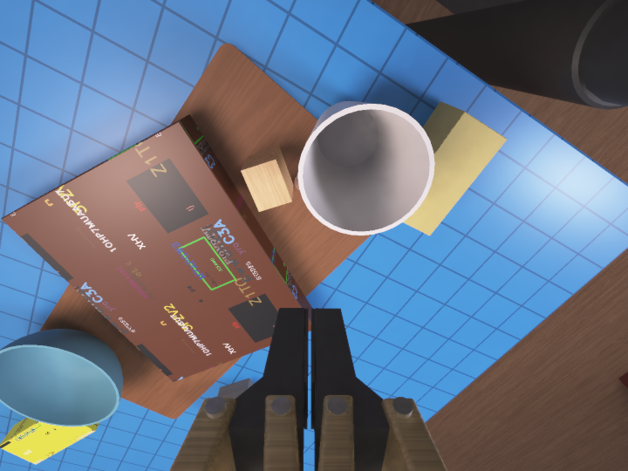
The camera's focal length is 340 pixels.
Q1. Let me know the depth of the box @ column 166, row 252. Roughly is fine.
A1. Around 32 centimetres.

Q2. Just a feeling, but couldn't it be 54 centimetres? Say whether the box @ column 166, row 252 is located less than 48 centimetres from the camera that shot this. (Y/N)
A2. Y

